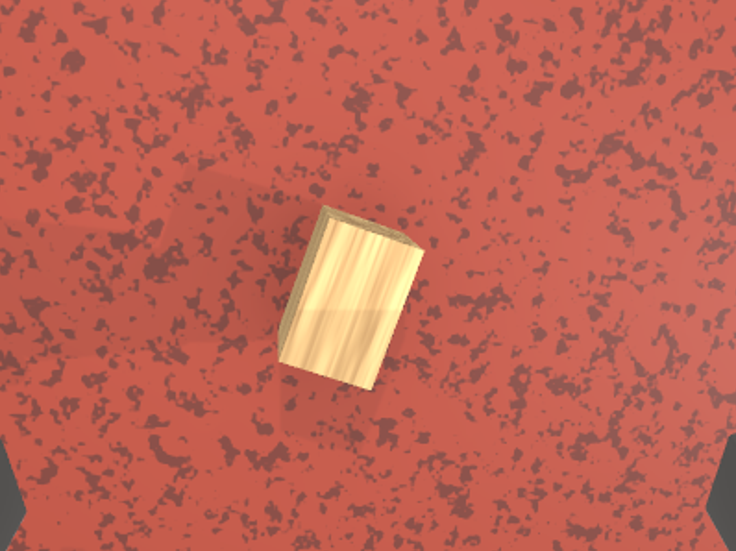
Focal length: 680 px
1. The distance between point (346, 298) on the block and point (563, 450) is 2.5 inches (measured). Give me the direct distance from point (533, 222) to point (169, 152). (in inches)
2.8 inches
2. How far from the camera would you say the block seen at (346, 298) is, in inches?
4.4 inches
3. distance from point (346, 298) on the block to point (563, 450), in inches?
2.5 inches
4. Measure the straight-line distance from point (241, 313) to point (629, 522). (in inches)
3.7 inches
